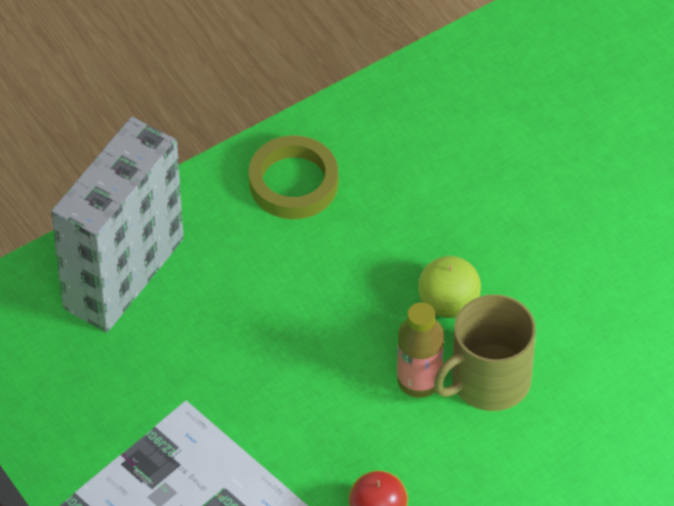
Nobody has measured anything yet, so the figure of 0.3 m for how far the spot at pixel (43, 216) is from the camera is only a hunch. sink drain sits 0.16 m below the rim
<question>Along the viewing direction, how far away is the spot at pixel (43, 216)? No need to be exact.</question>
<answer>4.8 m</answer>
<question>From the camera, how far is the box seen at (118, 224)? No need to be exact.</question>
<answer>3.7 m</answer>
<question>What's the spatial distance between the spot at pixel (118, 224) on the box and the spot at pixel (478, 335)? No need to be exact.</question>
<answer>0.4 m</answer>
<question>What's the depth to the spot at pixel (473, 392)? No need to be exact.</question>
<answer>3.7 m</answer>
